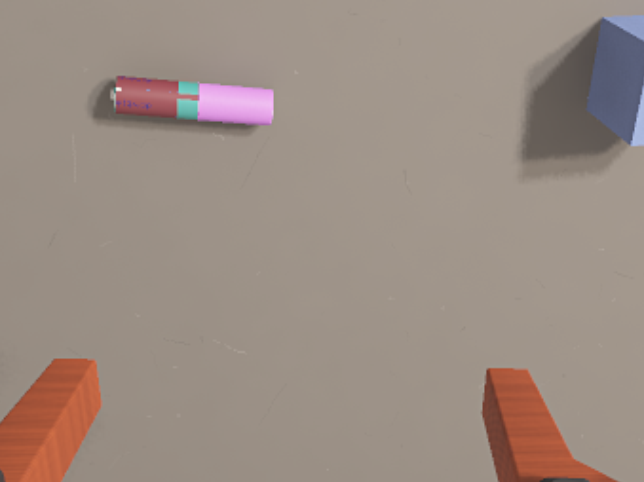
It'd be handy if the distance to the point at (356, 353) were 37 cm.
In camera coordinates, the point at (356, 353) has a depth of 29 cm.
